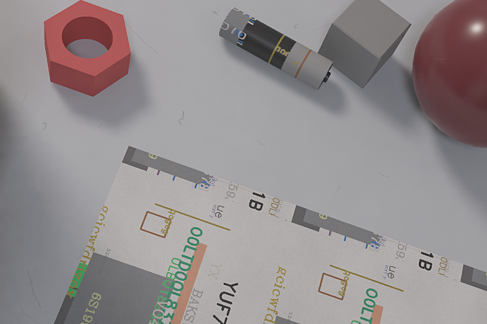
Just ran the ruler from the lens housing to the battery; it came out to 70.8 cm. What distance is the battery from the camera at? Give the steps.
Depth ~ 70.8 cm (as stated)
No estimate is needed, so the answer is 70.8 cm.
